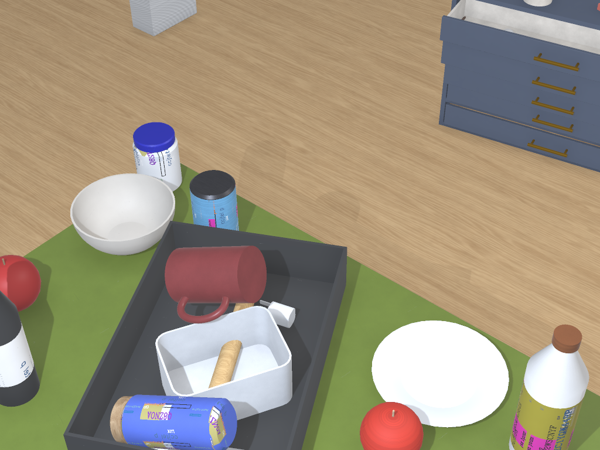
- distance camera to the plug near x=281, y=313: 1.279 meters
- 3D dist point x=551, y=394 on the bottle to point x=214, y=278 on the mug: 0.433 meters
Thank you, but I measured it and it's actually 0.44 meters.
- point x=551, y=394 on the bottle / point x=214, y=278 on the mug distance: 0.44 meters
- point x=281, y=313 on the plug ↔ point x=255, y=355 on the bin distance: 0.069 meters
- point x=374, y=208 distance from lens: 2.964 meters
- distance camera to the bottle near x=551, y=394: 1.043 meters
